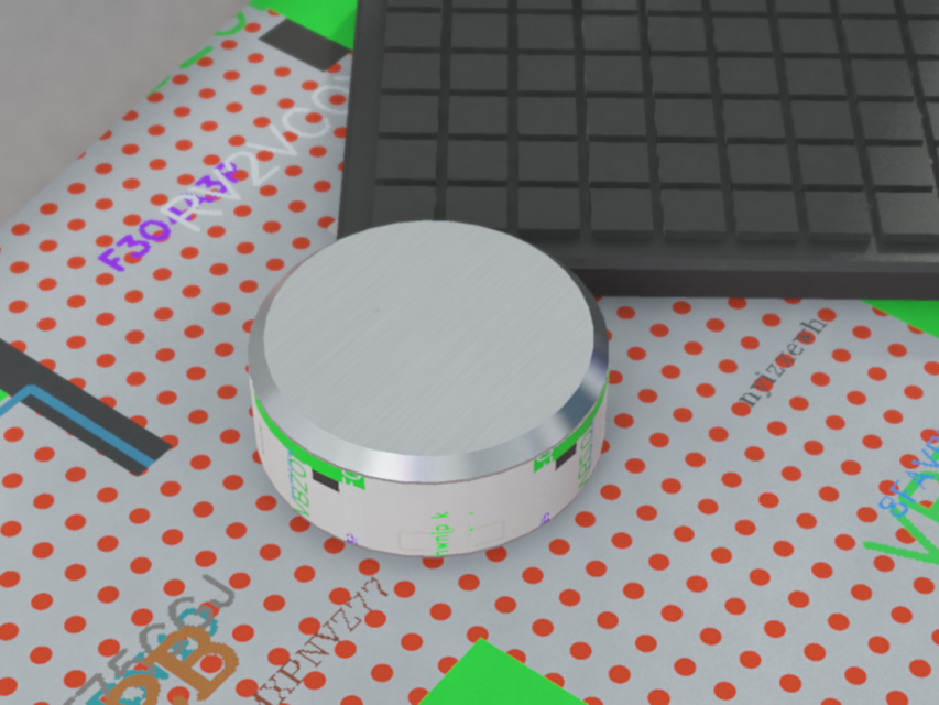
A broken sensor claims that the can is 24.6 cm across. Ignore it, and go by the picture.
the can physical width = 8.2 cm.
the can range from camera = 46 cm.
